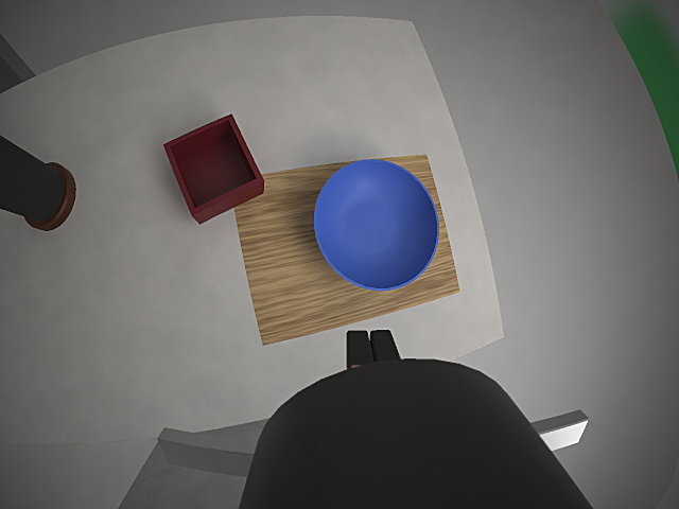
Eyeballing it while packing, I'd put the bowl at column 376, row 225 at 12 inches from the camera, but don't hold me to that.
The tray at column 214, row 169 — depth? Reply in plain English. About 14.4 inches.
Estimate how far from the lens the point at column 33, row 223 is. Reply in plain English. It's about 11.1 inches away.
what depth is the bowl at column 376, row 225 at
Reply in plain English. The depth is 16.1 inches.
